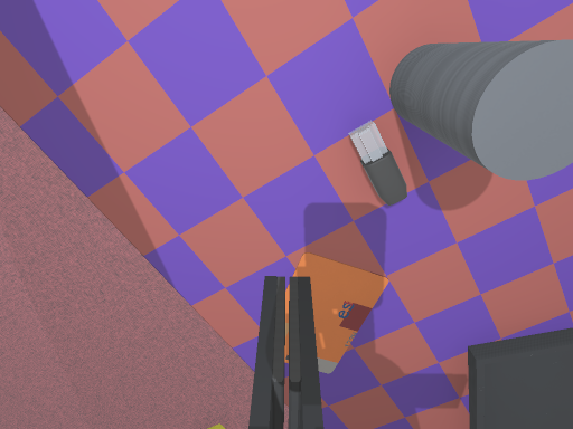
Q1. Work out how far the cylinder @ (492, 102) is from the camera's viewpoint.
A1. Around 8.2 centimetres.

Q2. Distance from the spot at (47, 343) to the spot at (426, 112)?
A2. Around 159.6 centimetres.

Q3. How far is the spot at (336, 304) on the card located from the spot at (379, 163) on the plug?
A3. Around 9.5 centimetres.

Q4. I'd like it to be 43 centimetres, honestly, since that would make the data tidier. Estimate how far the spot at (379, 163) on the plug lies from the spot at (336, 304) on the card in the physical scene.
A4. Around 9.5 centimetres.

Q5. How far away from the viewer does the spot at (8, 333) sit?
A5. Around 126.2 centimetres.

